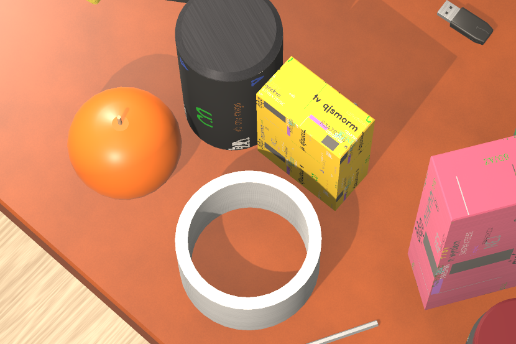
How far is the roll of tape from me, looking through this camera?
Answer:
1.063 meters.
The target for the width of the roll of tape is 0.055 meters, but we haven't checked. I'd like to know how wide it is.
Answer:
0.09 meters.
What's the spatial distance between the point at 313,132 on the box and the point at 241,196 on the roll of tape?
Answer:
0.089 meters.
